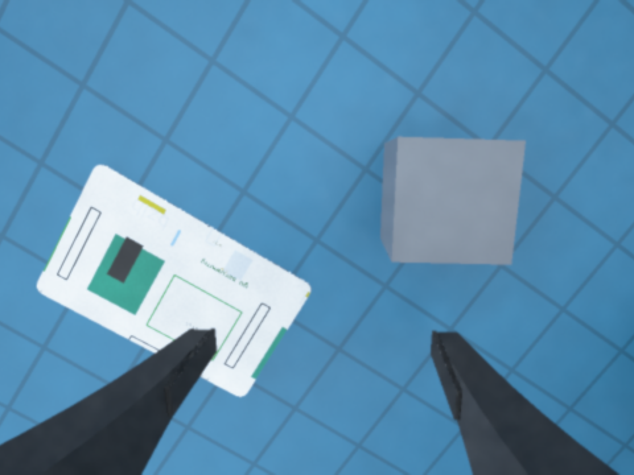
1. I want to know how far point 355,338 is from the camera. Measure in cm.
The depth is 14.3 centimeters.
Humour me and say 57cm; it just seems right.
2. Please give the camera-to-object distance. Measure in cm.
That's 14.3 centimeters.
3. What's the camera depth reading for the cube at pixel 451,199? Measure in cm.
Somewhere near 9.7 centimeters.
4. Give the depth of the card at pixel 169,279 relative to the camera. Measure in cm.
It's roughly 14.3 centimeters from the lens.
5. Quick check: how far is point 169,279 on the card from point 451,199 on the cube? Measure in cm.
I'd say 10.3 centimeters.
